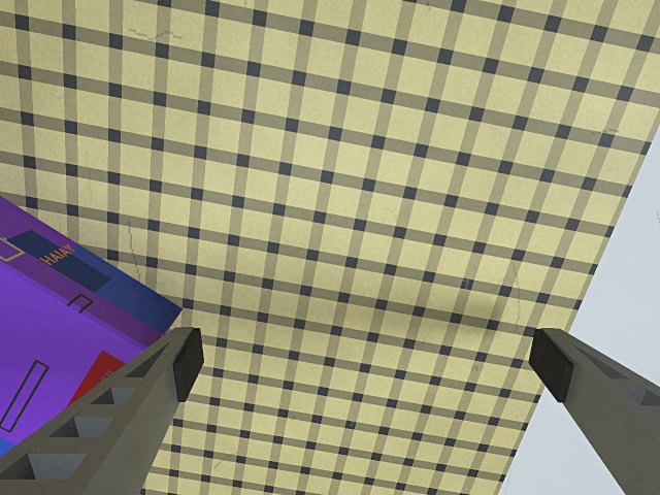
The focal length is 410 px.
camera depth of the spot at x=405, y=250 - 11.5 cm
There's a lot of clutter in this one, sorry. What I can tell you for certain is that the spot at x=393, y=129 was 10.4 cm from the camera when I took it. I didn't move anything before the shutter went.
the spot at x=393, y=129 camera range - 10.4 cm
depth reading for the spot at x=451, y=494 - 14.3 cm
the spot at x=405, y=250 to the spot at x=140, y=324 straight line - 7.2 cm
